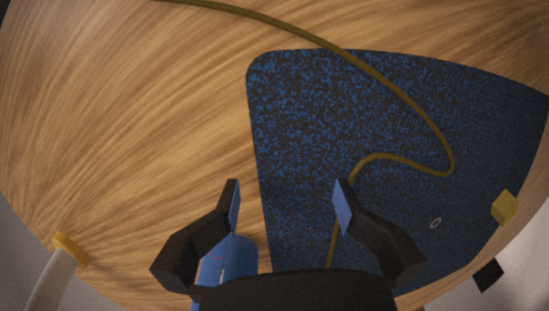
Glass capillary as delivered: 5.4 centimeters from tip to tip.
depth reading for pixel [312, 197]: 15.9 centimeters.
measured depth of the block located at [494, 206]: 18.9 centimeters.
